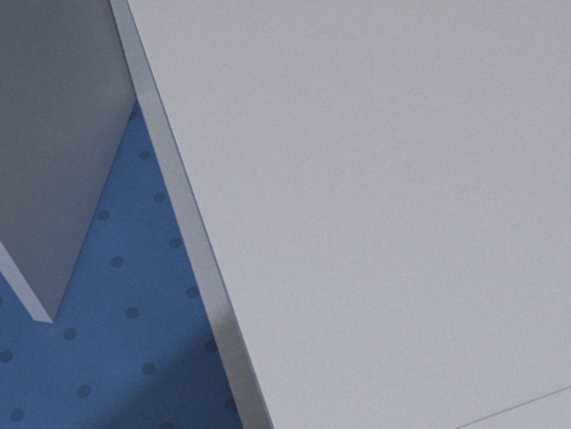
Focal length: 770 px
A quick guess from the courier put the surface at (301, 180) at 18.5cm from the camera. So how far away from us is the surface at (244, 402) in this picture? 49.2cm
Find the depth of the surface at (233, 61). 26.8cm
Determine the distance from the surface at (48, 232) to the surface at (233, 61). 28.8cm
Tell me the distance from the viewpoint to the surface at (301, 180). 23.9cm
